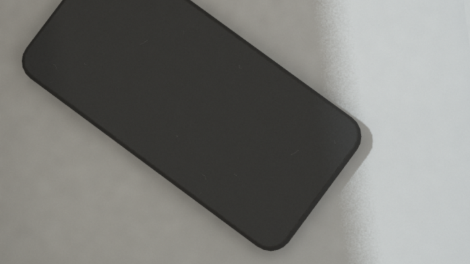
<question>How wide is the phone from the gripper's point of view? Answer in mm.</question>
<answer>76 mm</answer>
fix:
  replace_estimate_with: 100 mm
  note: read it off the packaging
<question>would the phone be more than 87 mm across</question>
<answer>yep</answer>
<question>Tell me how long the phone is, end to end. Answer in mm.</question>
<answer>208 mm</answer>
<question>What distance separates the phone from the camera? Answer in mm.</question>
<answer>961 mm</answer>
